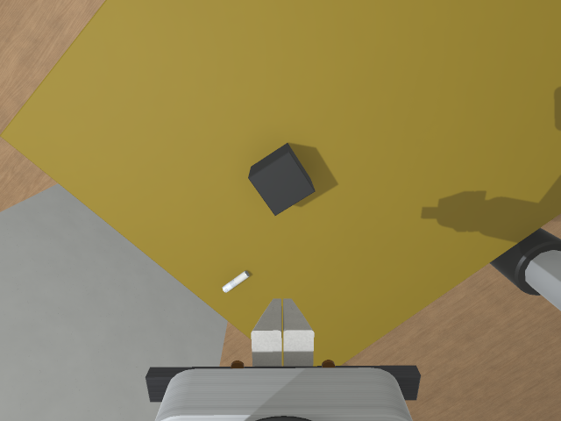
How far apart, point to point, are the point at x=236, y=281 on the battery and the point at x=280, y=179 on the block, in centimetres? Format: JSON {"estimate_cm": 18.4}
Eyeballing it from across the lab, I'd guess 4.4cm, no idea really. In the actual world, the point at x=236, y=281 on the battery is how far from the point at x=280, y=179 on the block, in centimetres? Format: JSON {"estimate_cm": 18.4}
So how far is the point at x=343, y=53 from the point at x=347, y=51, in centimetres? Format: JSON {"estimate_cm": 0.5}
